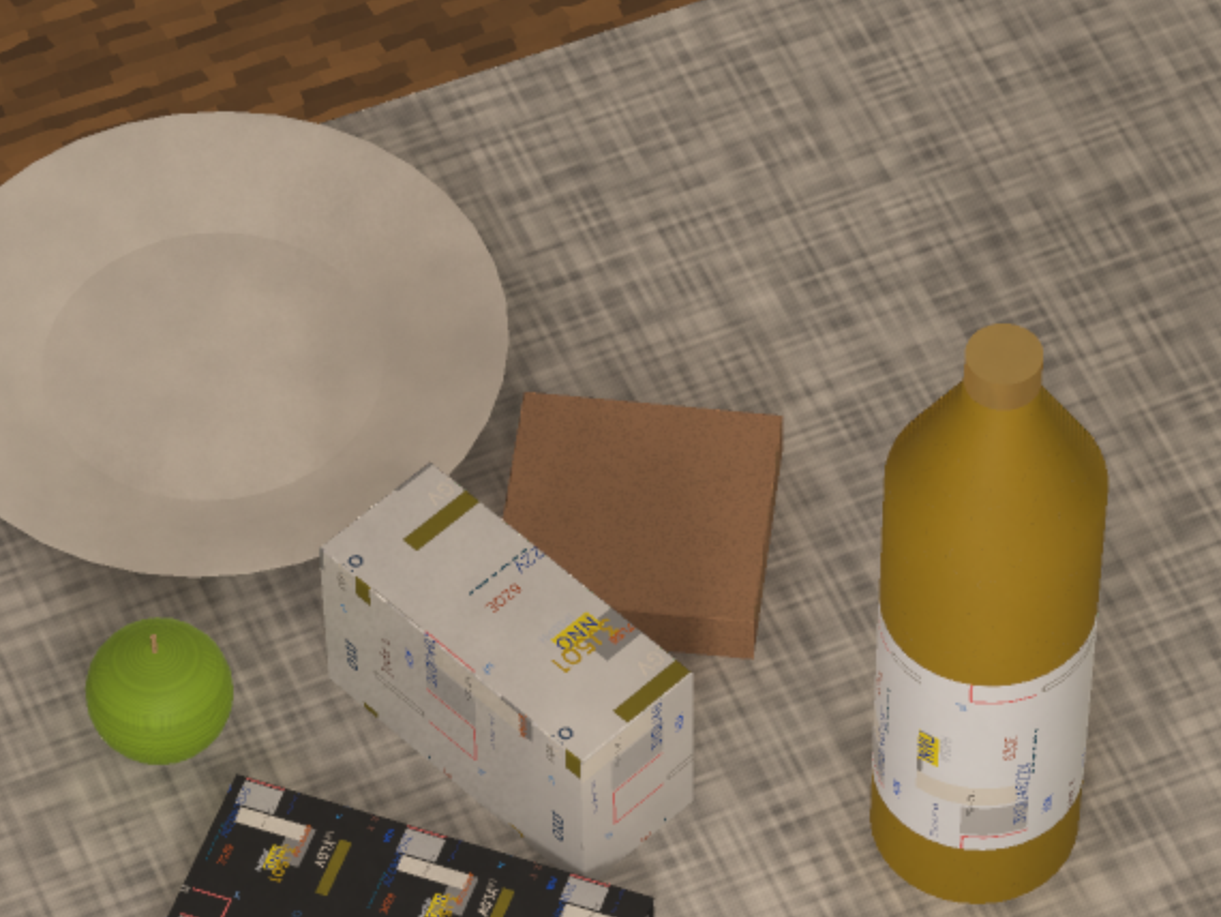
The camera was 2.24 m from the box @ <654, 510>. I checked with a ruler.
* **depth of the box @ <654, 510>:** 2.24 m.
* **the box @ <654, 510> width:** 0.09 m.
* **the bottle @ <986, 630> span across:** 0.07 m.
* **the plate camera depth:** 2.31 m.
